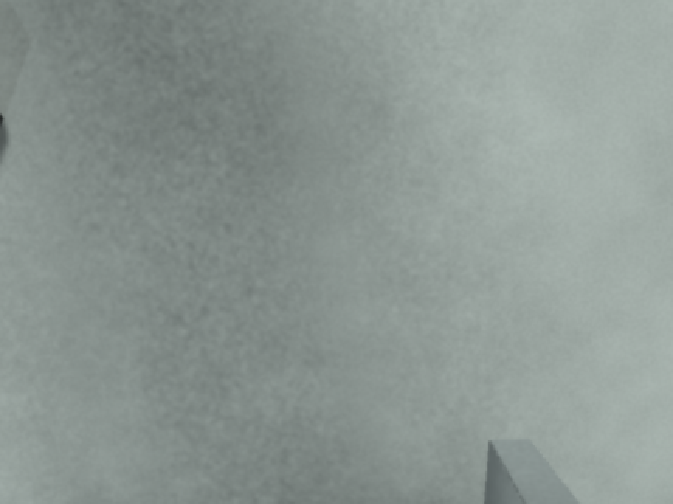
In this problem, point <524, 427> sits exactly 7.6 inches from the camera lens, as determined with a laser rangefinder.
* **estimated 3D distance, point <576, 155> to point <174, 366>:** 3.5 inches
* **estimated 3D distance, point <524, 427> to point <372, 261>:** 1.9 inches
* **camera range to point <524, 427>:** 7.6 inches
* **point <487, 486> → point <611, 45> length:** 4 inches
